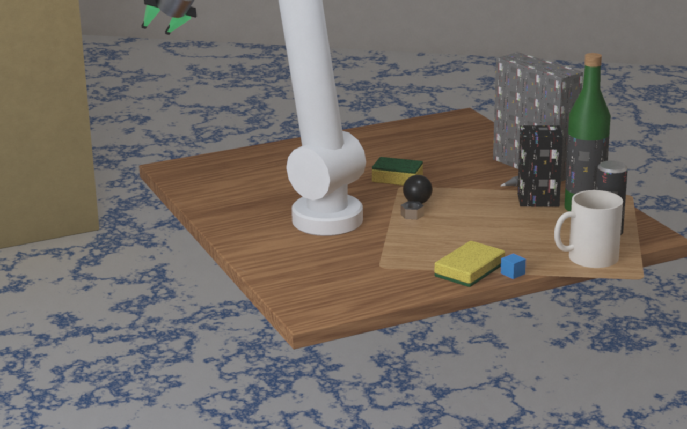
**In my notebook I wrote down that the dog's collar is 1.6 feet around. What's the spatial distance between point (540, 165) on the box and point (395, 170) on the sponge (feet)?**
1 foot

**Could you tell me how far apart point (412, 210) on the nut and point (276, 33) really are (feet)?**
12.3 feet

